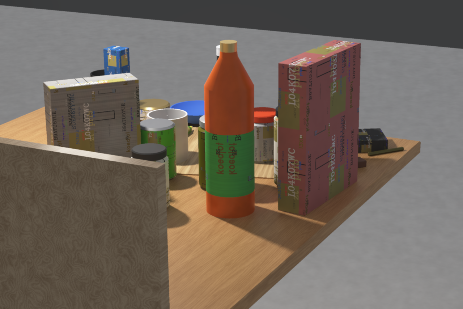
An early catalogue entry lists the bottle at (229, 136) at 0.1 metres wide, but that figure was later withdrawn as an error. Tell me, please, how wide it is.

0.09 metres

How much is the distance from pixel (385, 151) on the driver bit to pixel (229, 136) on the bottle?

0.5 metres

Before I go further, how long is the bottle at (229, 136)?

0.32 metres

